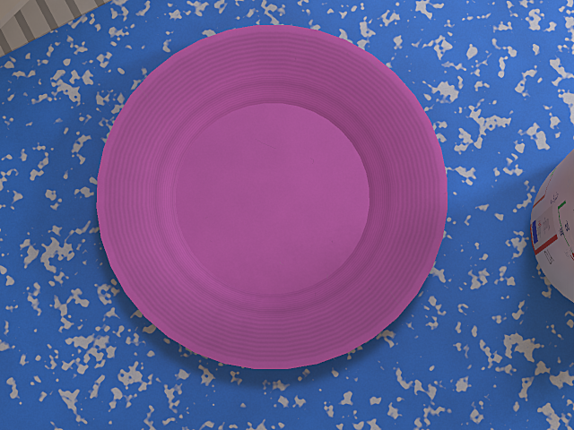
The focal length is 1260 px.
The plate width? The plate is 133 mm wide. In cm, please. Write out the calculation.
Physical span ~ 13.3 cm (as stated)
There's nothing to calculate: the width is 13.3 cm.
